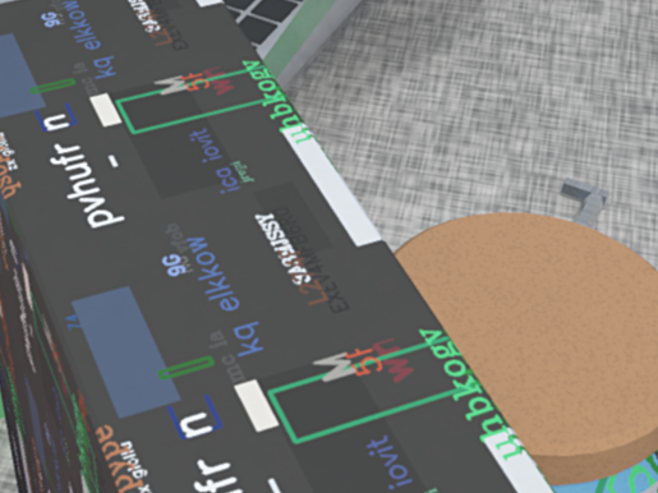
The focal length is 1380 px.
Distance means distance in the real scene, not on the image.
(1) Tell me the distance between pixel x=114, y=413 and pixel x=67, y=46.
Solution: about 9.6 cm
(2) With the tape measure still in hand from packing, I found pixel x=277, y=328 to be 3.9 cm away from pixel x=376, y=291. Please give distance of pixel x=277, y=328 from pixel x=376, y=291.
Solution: 3.9 cm
